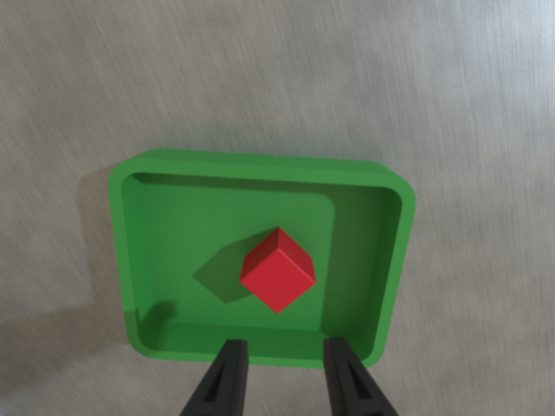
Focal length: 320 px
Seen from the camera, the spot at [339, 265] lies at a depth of 17 centimeters.
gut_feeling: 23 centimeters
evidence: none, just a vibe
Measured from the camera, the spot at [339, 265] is 17 centimeters away.
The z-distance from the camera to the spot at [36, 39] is 14 centimeters.
